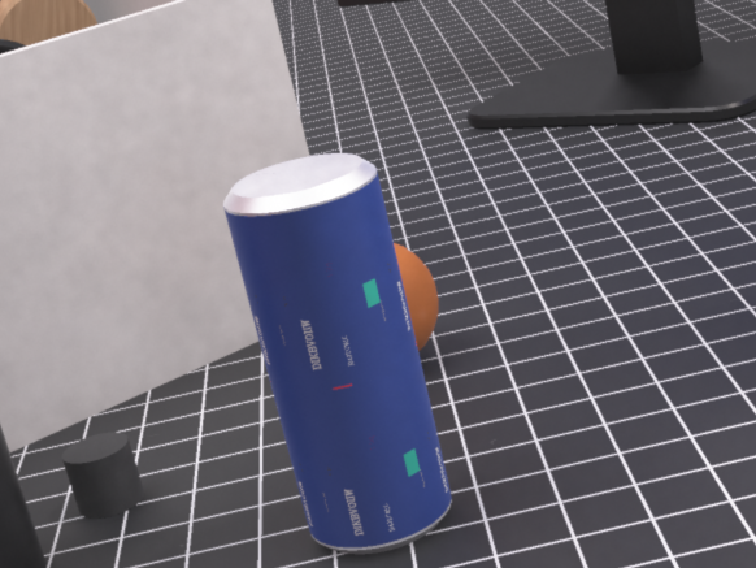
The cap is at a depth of 63 centimetres.
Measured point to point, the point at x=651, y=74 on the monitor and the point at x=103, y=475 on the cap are 59.8 centimetres apart.
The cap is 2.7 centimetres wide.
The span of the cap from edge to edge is 2.7 centimetres.
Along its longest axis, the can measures 14.3 centimetres.
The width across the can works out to 5.3 centimetres.
